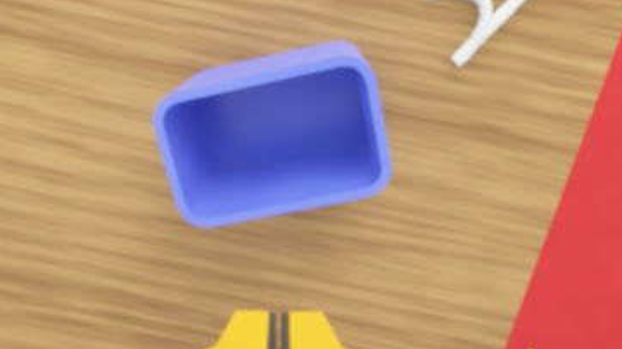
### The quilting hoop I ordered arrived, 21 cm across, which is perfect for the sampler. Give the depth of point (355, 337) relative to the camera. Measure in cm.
Maybe 34.7 cm.

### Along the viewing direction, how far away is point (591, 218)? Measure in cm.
Looks like 32.5 cm.

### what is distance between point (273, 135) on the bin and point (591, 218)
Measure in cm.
roughly 17.4 cm

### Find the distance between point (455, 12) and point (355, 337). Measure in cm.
Roughly 18.7 cm.

